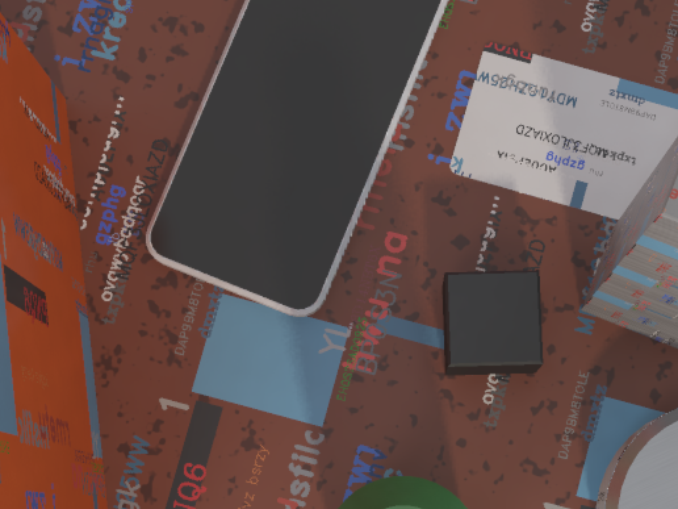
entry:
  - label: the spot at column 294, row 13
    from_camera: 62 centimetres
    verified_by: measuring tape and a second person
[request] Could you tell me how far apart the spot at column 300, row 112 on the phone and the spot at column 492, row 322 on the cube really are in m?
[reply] 0.113 m
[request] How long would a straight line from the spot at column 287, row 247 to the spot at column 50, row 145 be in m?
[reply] Straight line: 0.094 m.
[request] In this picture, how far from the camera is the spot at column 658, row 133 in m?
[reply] Depth: 0.614 m.
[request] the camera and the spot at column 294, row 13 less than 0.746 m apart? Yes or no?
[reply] yes
